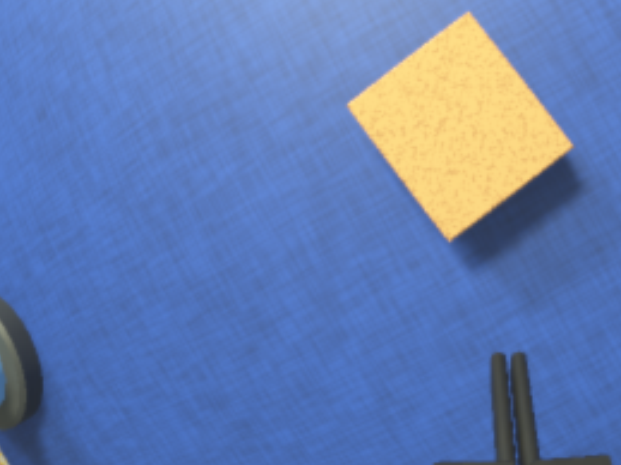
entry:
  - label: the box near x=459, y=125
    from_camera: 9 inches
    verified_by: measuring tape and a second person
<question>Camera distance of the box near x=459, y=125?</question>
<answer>9 inches</answer>
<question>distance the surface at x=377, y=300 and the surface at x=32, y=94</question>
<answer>~9.6 inches</answer>
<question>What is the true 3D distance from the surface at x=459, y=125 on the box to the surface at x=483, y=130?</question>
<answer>~0.4 inches</answer>
